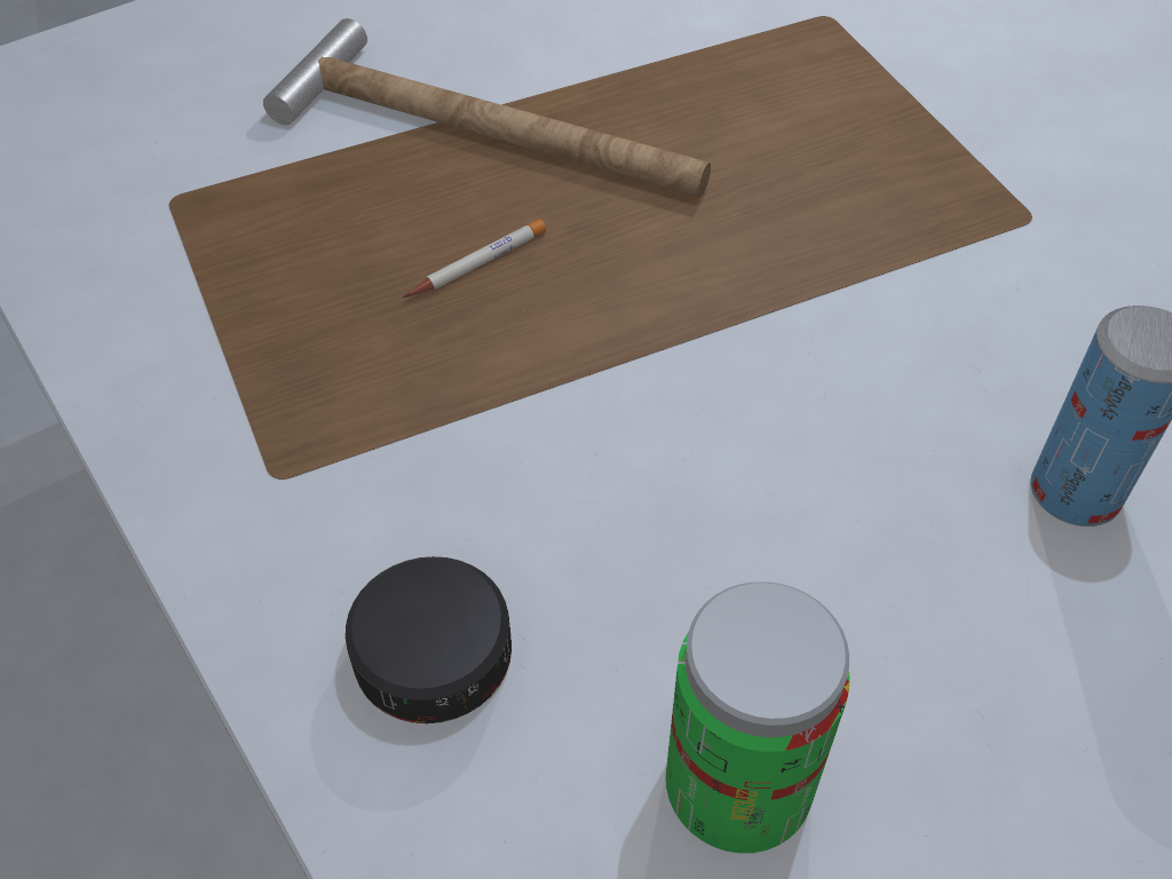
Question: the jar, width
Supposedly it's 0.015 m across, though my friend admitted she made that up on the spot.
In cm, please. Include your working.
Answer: Distance from the camera ≈ 53.1 cm
Opposite edges: (675, 691), (832, 743)
Size in pixels = √((832 − 675)² + (743 − 691)²) = 165 px
Focal length ≈ 1260 px
True size = distance from the camera × size in pixels / focal length = 53.1 × 165 / 1260 = 7.0 cm
